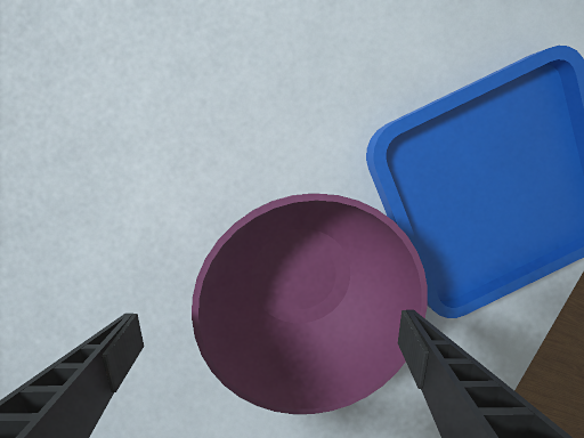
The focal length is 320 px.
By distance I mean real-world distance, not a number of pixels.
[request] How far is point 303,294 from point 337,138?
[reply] 94 mm
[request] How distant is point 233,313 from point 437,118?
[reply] 159 mm
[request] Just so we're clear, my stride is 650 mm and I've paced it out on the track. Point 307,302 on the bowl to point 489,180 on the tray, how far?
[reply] 133 mm
